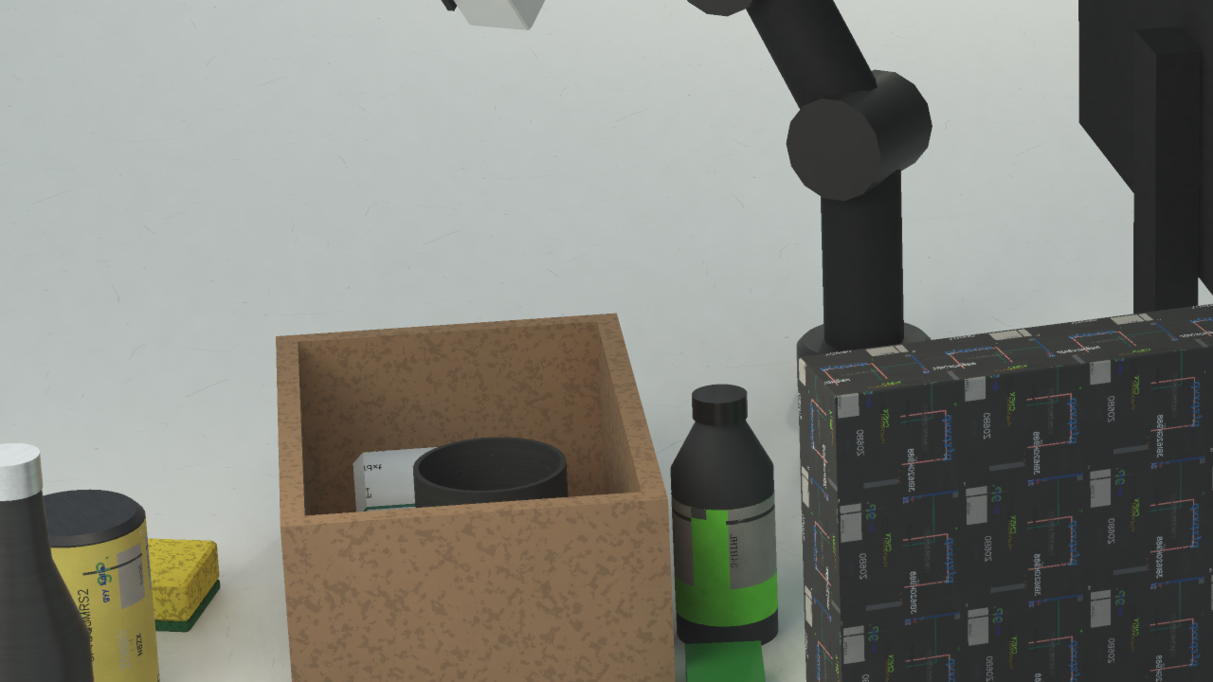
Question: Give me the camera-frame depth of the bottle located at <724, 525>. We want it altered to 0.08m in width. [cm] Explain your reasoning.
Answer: Physical size: about 5.5 cm
Edge pixels: (671, 517), (774, 513)
Apparent size = sqrt((774 - 671)^2 + (517 - 513)^2) = 103 px
Focal length: about 3980 px
Distance = focal length * physical size / apparent size = 3980 * 5.5 / 103 = 212.5 cm
